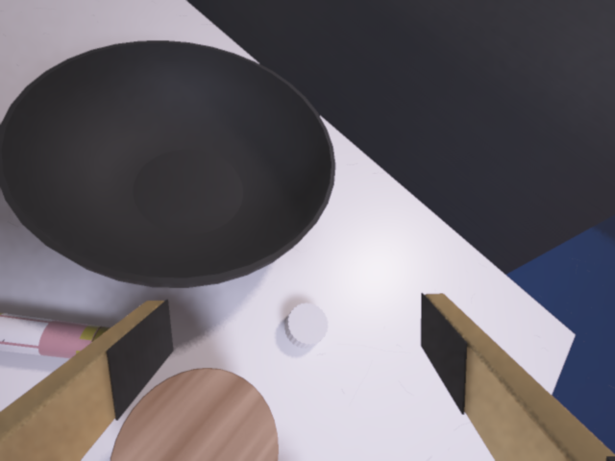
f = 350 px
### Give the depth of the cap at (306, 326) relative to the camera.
0.22m.

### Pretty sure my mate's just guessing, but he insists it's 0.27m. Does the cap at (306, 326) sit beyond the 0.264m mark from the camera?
Nope.

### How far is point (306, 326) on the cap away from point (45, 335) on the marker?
0.139m.

